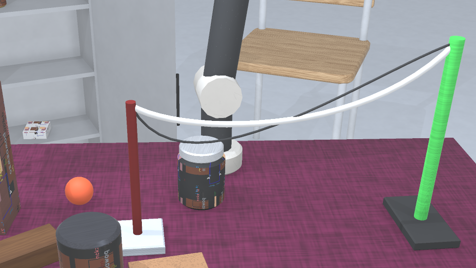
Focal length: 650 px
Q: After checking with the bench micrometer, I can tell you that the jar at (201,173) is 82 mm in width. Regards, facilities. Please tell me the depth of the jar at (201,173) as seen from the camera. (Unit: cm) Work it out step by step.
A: True span = 8.2 cm (as stated)
Endpoints: (177, 175), (224, 175)
Apparent span = 224 - 177 = 47 px
Distance from the camera = focal length * true span / apparent span = 650 * 8.2 / 47 = 113.4 cm
